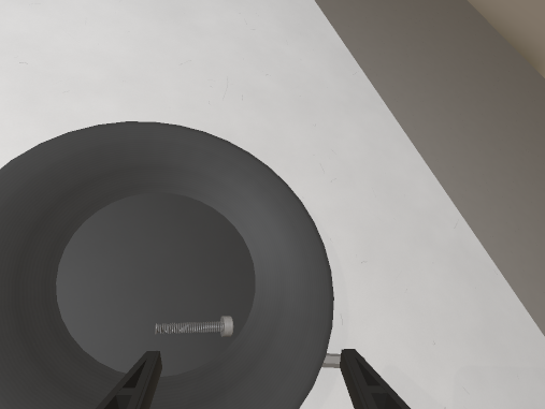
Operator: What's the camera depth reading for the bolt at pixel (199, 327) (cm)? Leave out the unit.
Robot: 14
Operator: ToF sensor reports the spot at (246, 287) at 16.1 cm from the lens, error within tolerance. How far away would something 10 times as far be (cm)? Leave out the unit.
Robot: 161
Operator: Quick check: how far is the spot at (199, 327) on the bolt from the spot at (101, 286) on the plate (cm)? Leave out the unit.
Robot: 4.9
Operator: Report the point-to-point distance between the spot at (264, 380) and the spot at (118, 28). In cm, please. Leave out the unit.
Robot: 26.3
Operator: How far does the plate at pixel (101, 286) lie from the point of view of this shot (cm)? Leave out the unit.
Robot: 13.4
